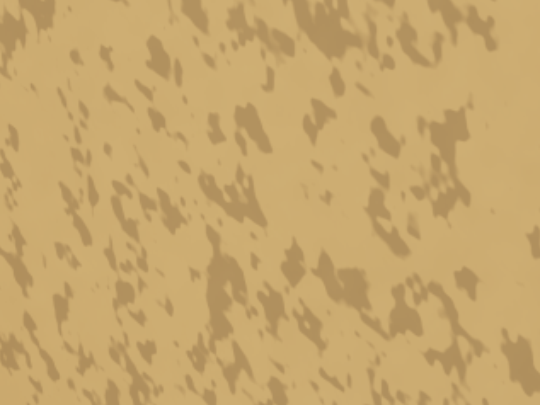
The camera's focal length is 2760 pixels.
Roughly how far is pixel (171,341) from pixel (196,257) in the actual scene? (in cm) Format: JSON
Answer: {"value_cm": 1.3}
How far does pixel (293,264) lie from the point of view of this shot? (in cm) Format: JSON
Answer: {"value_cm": 22.6}
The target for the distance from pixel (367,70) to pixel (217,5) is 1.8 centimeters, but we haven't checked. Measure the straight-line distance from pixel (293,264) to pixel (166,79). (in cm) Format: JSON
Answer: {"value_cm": 2}
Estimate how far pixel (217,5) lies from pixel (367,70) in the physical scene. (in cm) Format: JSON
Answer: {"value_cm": 2}
